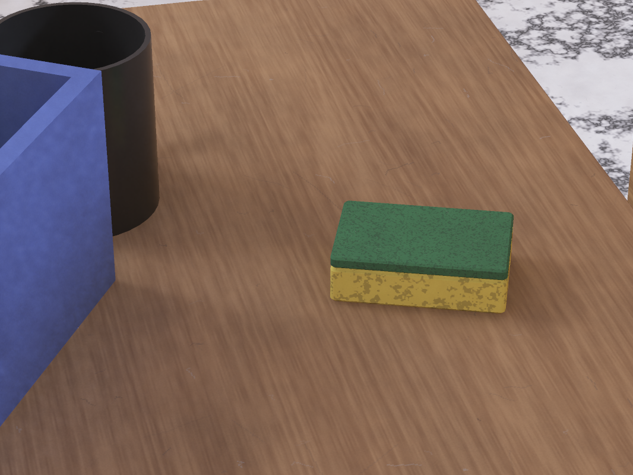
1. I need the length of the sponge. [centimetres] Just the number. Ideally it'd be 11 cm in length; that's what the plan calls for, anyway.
8.9
